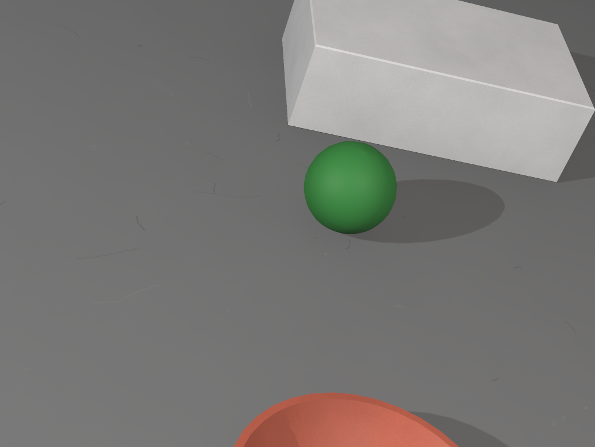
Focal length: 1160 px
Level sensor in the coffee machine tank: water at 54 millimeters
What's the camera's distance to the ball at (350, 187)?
approximately 513 millimeters
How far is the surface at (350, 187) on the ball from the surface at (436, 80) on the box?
approximately 103 millimeters
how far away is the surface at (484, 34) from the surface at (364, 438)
approximately 279 millimeters
